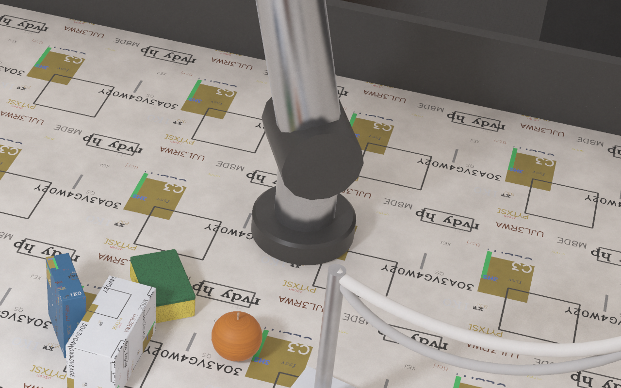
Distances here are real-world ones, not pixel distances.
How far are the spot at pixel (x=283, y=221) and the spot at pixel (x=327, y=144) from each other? 0.5 ft
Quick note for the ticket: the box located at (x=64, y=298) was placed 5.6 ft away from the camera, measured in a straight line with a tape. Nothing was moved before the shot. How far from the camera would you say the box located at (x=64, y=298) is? 5.6 ft
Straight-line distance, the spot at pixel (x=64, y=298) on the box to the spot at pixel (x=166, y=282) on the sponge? 0.5 ft
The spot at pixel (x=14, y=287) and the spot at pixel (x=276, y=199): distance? 1.2 ft
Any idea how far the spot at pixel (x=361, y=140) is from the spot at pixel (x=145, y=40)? 1.3 ft
